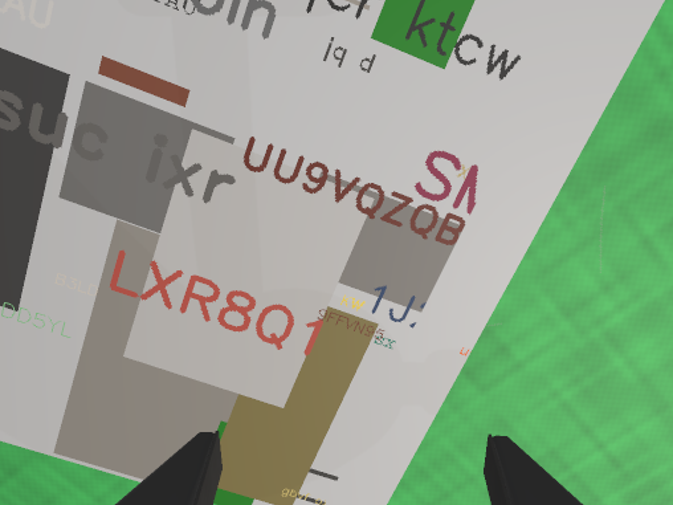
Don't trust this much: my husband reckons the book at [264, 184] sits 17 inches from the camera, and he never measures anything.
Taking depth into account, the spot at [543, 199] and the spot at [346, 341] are 2.6 inches apart.
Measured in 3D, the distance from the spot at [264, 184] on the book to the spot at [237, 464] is 3.6 inches.
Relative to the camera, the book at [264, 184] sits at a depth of 6.4 inches.
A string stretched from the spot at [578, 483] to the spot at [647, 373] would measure 1.9 inches.
